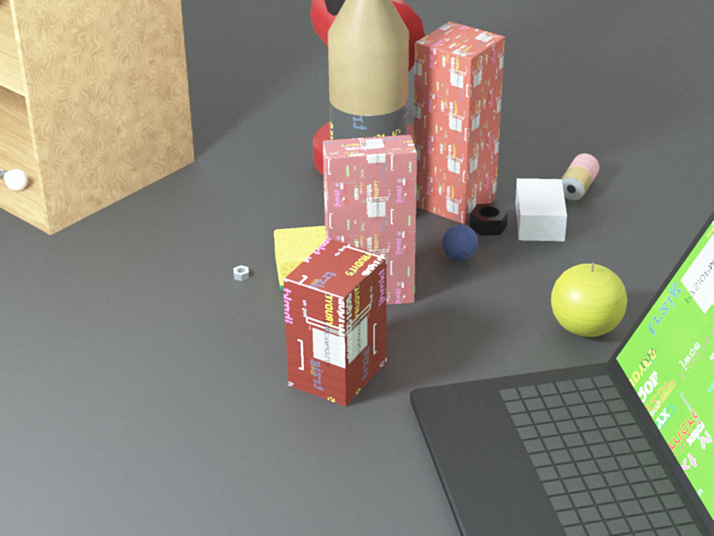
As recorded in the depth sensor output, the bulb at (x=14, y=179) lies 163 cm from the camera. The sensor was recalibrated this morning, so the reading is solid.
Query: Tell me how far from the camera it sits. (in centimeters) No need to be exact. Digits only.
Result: 163
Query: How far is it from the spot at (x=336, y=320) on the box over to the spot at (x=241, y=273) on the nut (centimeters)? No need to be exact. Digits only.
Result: 26
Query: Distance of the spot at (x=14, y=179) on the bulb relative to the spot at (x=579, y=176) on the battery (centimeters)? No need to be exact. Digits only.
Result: 67
